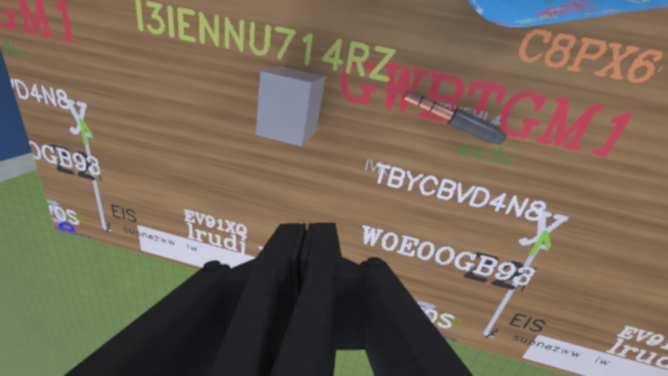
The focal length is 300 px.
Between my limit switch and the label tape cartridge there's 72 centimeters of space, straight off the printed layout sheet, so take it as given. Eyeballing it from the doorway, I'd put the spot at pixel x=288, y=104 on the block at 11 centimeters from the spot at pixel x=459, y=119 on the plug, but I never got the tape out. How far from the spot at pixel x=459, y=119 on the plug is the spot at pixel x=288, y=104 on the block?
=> 9 centimeters
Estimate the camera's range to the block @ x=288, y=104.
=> 16 centimeters
